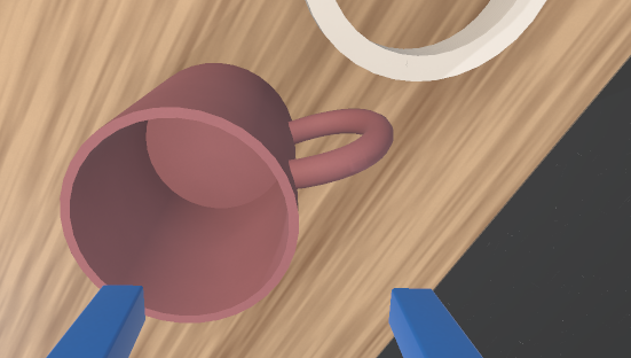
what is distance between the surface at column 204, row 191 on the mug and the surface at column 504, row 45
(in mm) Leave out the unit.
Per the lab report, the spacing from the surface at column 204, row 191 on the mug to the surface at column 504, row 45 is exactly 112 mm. 112
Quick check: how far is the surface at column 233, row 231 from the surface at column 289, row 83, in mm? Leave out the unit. 55
